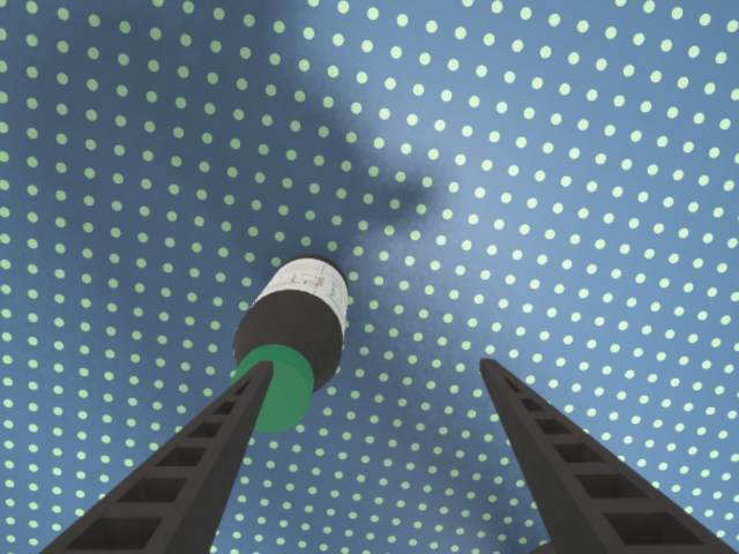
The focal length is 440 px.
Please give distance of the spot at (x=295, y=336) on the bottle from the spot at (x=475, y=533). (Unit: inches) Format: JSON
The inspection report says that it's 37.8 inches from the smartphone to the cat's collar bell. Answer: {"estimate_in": 10.6}
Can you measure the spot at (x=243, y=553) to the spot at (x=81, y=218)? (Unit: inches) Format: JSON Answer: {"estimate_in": 10.9}
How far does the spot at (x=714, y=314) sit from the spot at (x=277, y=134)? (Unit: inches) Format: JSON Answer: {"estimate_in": 12.4}
